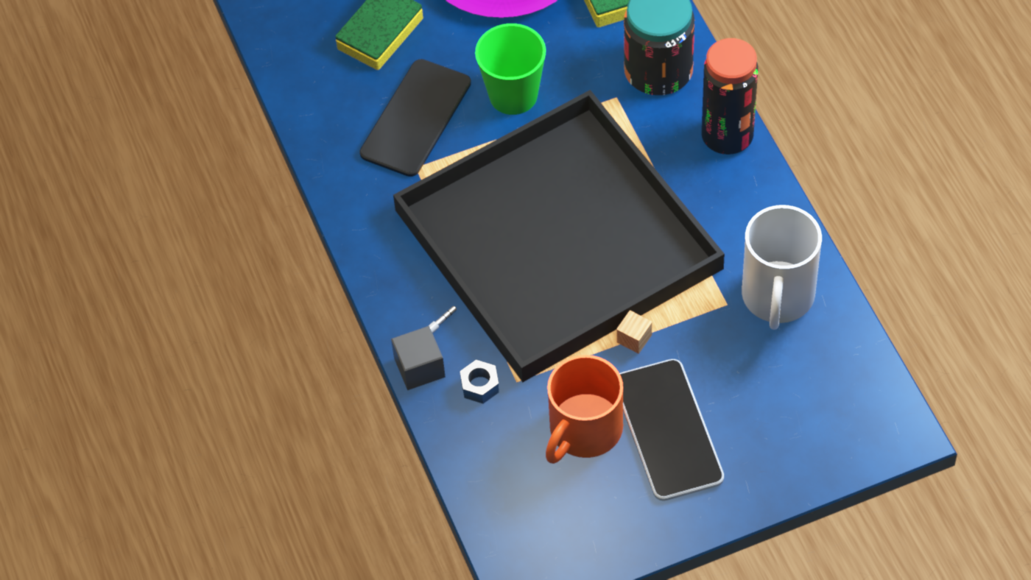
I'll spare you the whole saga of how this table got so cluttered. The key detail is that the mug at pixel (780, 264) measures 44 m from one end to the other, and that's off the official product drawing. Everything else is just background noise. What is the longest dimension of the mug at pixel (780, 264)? I think there's been a mix-up: it looks like 0.14 m, not 44 m.
